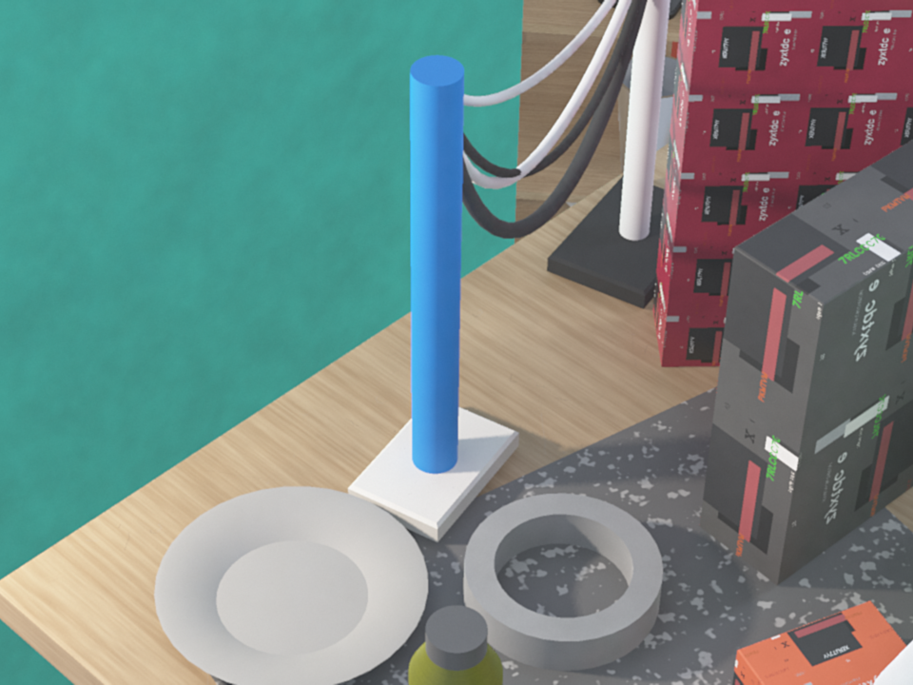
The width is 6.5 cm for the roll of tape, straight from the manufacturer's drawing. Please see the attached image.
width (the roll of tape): 6.5 cm
